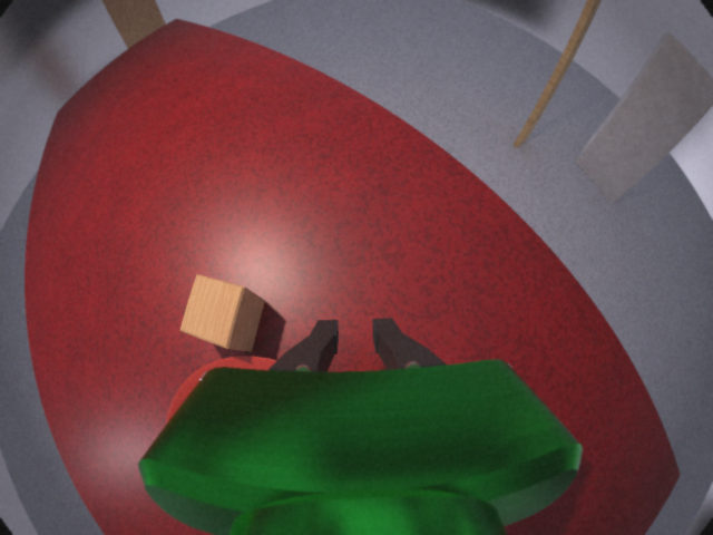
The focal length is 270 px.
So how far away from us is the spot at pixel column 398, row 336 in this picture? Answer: 11.4 centimetres.
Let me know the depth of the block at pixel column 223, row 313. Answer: 15.7 centimetres.
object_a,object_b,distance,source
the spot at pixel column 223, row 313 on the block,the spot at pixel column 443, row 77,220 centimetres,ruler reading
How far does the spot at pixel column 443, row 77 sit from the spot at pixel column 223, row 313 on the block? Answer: 220 centimetres.
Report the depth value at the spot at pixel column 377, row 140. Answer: 25.3 centimetres.
